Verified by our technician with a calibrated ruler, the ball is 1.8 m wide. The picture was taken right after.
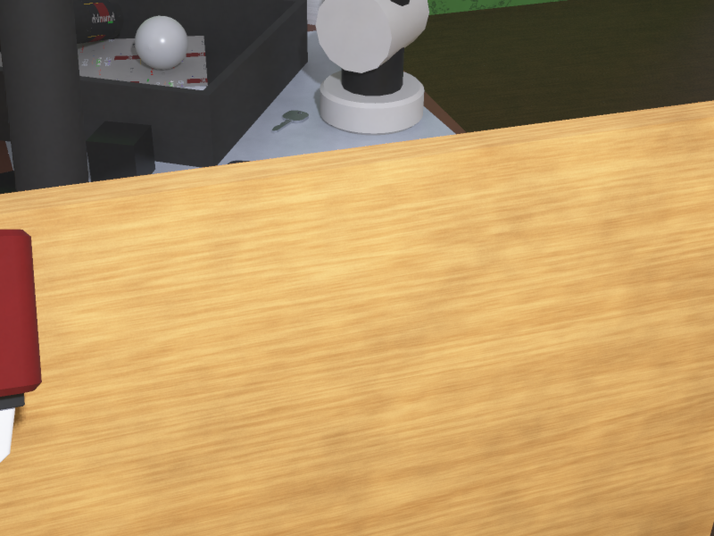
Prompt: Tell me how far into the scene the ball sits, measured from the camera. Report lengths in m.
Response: around 1.09 m

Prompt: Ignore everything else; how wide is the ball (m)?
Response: About 0.055 m, going by the photo. Is 1.8 m a typo?

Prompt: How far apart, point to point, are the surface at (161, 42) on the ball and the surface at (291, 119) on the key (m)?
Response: around 0.16 m

